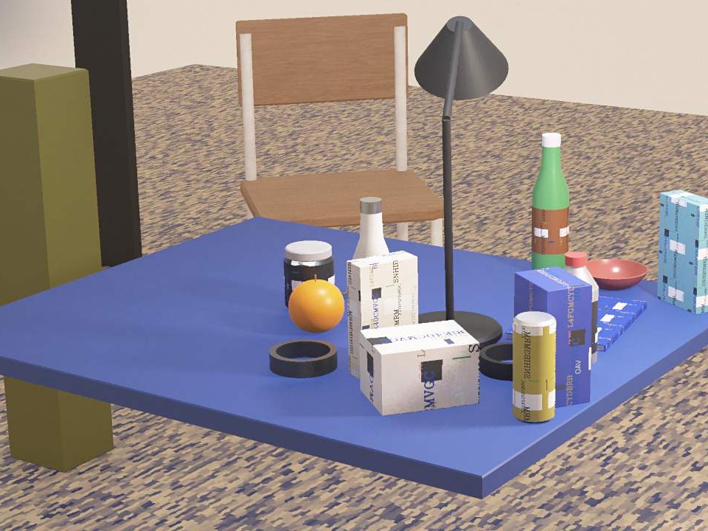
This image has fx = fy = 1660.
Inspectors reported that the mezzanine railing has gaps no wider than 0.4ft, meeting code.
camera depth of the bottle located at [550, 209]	8.7ft
